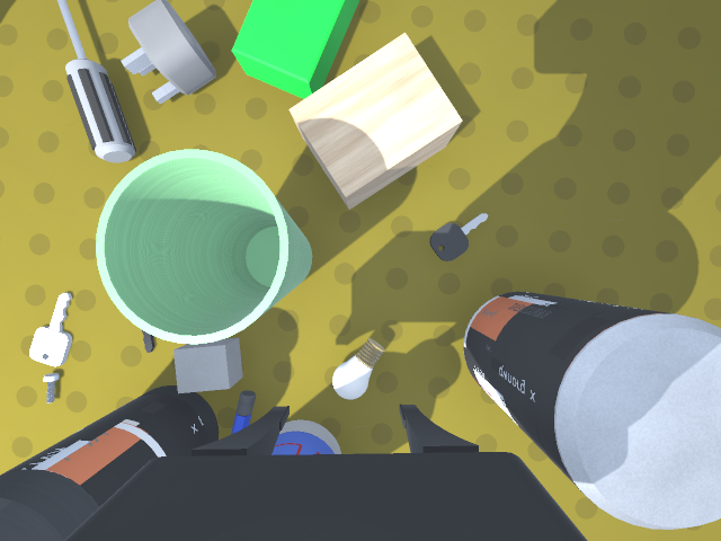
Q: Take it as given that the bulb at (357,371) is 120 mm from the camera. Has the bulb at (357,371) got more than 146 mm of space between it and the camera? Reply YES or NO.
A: NO
